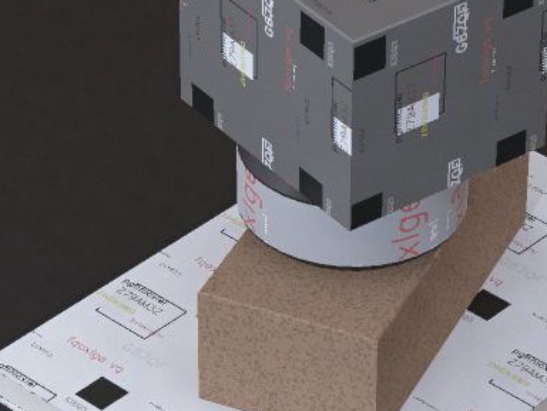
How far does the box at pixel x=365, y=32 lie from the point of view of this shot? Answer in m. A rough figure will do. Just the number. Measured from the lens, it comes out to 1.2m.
1.2
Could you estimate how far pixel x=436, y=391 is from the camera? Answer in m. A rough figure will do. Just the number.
1.3
